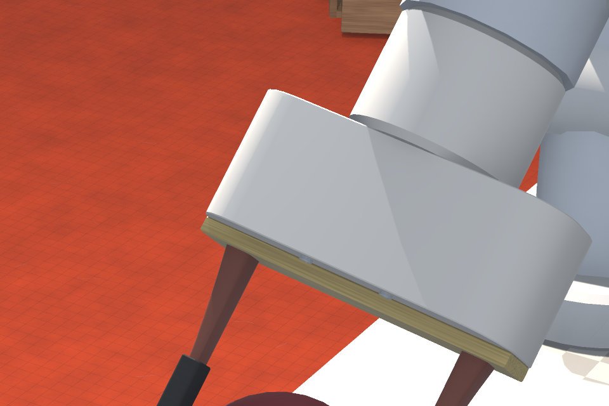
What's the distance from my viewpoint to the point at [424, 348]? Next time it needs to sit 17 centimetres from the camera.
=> 137 centimetres
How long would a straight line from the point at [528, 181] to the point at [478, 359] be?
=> 231.2 centimetres
